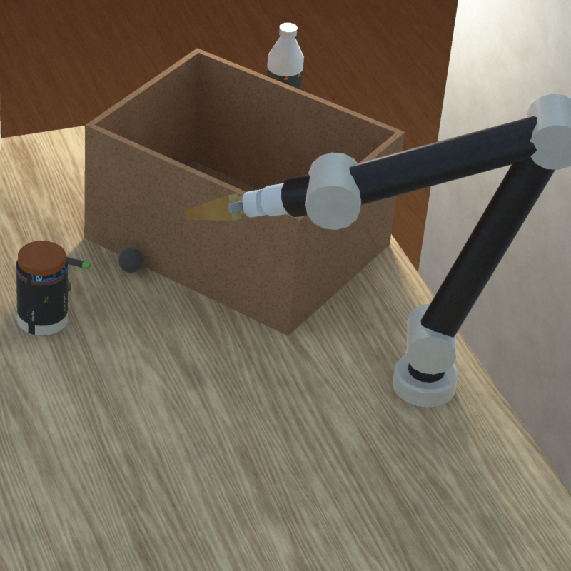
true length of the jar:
0.15 m
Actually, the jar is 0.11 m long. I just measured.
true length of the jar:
0.11 m
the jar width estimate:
0.06 m
